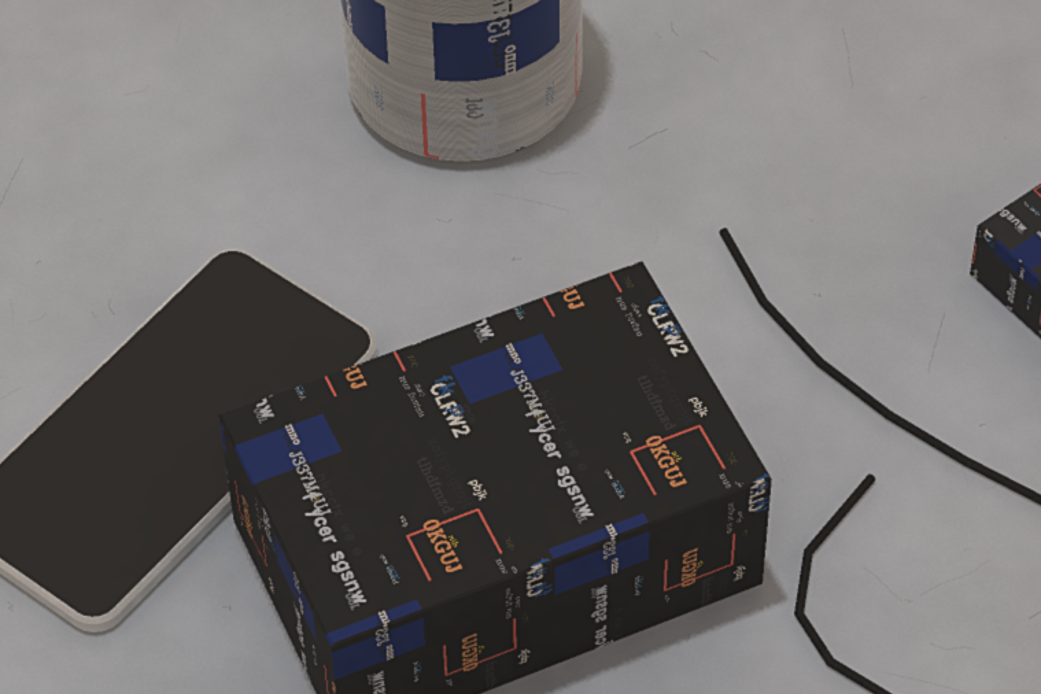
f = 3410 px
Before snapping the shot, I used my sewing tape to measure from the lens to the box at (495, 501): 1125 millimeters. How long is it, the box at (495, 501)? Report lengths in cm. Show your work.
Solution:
Depth ~ 112.5 cm (your figure)
Endpoints: (266, 586), (729, 406)
Size in pixels = sqrt((729 - 266)**2 + (586 - 406)**2) = 497 px
True size = depth * size in pixels / focal length = 112.5 * 497 / 3410 = 16.4 cm
